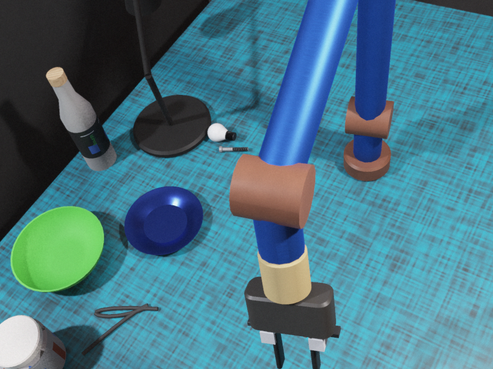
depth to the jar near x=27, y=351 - 806 mm
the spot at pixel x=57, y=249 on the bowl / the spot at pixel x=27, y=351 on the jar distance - 242 mm
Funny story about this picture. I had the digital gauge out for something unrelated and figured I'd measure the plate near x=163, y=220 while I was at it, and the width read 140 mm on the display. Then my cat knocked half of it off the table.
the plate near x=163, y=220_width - 140 mm
